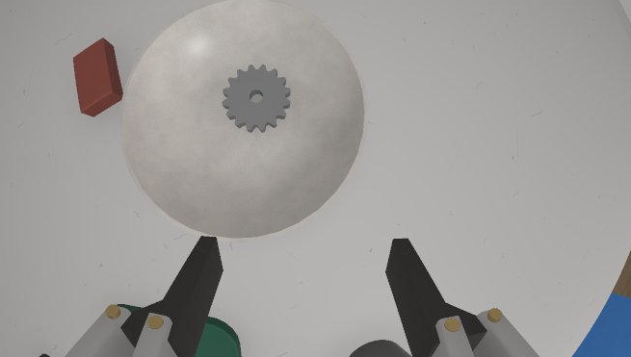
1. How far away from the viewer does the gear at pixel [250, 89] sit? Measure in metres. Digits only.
0.199
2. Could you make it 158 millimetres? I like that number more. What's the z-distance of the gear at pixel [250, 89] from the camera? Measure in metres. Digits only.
0.199
